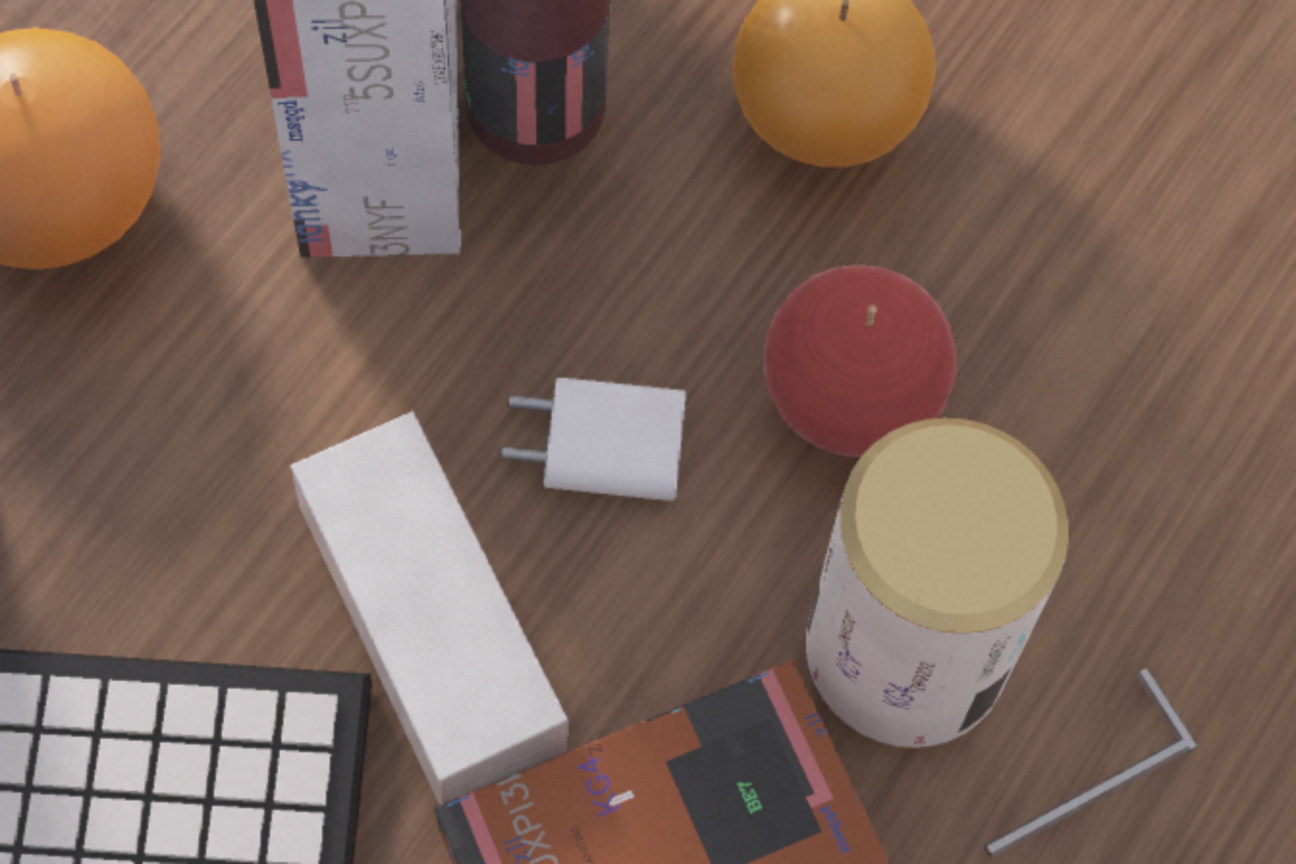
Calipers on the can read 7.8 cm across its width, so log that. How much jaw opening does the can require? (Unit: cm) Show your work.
True size = 7.8 cm (given)
No estimate is needed, so the answer is 7.8 cm.
